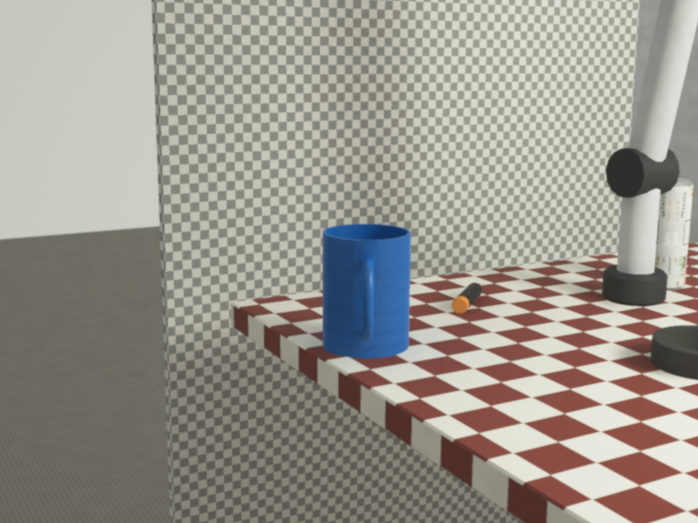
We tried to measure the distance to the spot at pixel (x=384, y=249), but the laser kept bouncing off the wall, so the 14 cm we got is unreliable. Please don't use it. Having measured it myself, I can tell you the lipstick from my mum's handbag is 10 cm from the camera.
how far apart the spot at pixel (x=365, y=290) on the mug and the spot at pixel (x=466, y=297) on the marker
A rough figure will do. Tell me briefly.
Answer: Somewhere around 24 cm.
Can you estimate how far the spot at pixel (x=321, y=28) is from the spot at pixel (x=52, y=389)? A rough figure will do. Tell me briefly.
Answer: 193 cm
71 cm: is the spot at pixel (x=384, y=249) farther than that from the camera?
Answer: yes
